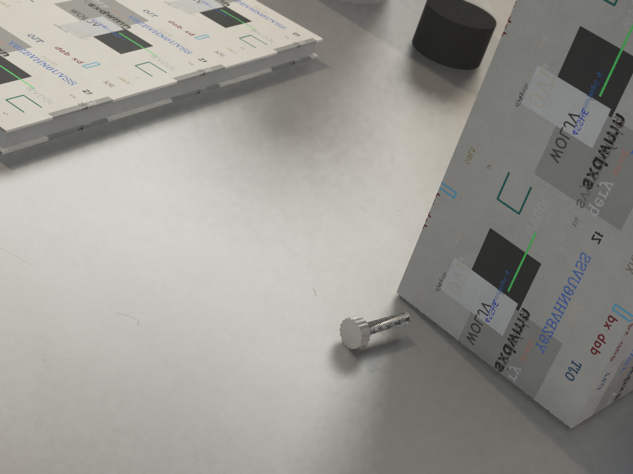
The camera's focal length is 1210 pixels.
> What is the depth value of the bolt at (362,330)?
360 millimeters
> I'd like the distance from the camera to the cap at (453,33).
570 millimeters
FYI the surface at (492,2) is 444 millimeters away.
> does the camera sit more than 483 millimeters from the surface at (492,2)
No
